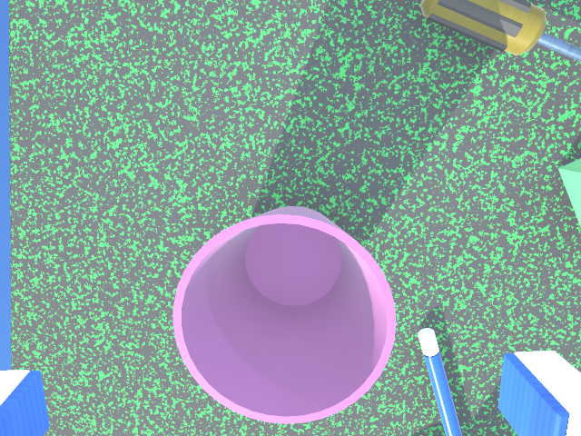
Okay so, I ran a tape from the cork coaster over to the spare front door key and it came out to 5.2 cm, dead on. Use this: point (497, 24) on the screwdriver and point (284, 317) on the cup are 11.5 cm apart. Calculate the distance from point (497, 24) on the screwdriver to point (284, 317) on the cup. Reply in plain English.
Straight-line distance, point (497, 24) on the screwdriver to point (284, 317) on the cup: 11.5 cm.
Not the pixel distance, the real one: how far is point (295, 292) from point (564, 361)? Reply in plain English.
Taking depth into account, point (295, 292) and point (564, 361) are 11.1 cm apart.
